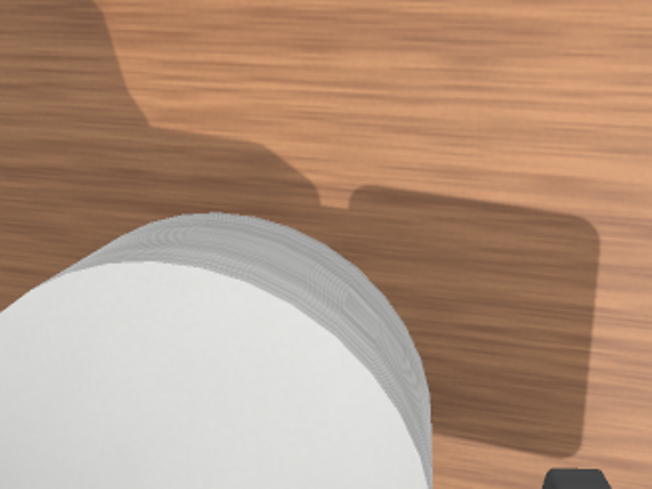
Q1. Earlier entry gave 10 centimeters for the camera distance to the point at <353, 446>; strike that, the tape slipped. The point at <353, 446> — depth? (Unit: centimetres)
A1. 7.9

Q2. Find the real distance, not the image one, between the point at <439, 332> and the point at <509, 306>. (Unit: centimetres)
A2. 1

